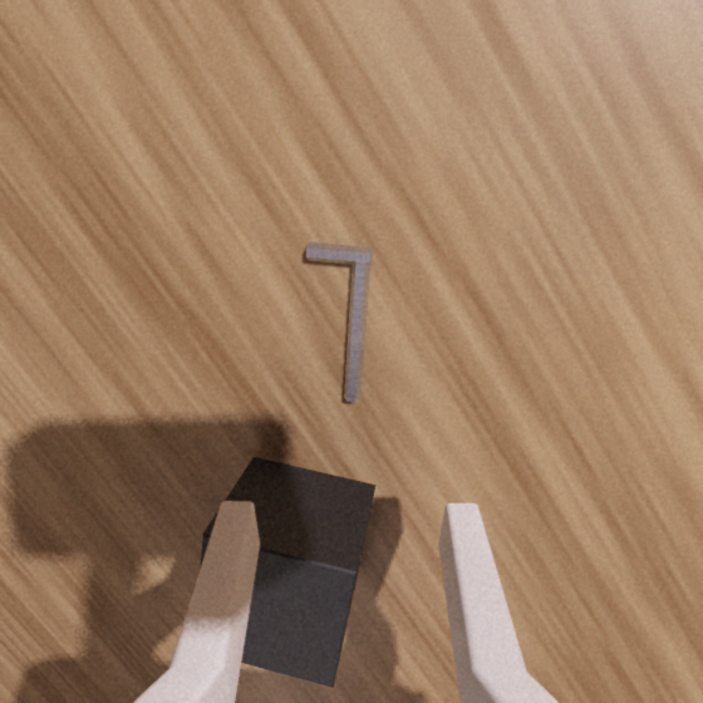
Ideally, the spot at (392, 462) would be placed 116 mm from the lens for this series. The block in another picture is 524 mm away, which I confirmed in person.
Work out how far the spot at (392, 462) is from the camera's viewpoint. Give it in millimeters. 142
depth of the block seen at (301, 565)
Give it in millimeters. 115
